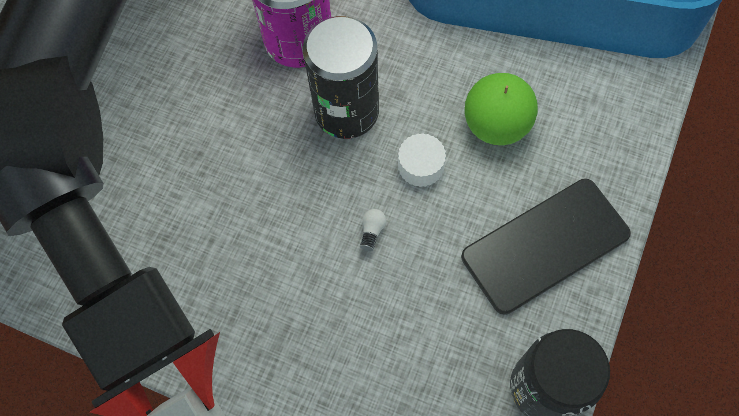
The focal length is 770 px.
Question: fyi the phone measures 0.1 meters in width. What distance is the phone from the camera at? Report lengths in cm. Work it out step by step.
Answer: Physical span = 10.0 cm (as stated)
Edge pixels: (525, 212), (566, 278)
Span in pixels = √((566 - 525)² + (278 - 212)²) = 78 px
Depth = focal length × physical span / span in pixels = 770 × 10.0 / 78 = 98.7 cm
